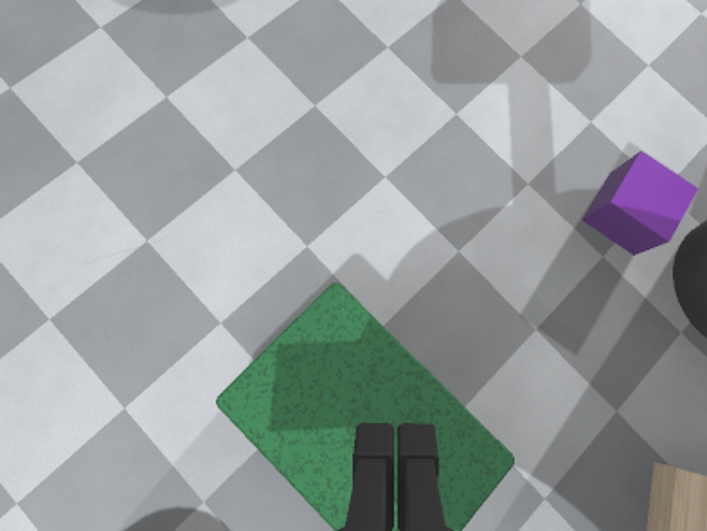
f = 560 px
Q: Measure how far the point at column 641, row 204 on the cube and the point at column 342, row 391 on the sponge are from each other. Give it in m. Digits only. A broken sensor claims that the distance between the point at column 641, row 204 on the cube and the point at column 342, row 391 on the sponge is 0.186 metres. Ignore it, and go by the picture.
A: 0.147
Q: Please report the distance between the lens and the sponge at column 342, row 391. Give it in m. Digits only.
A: 0.207
